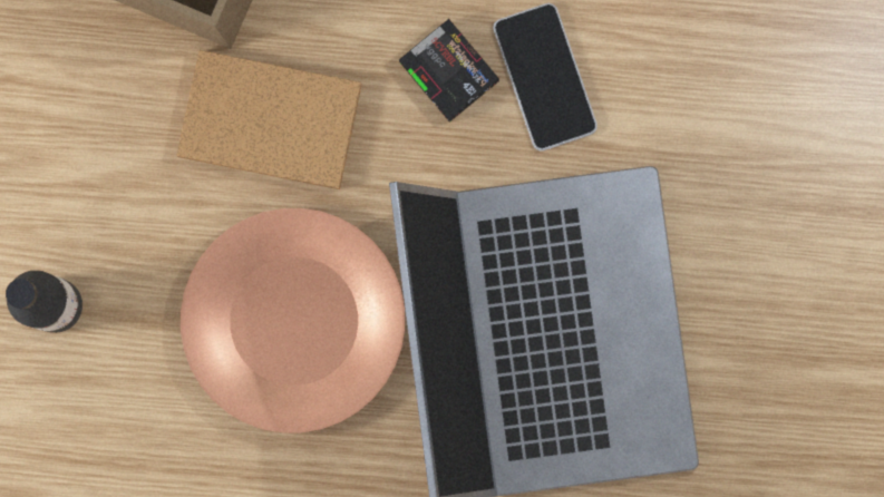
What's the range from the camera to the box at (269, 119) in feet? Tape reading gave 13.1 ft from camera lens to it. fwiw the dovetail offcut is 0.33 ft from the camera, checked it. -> 13.1 ft
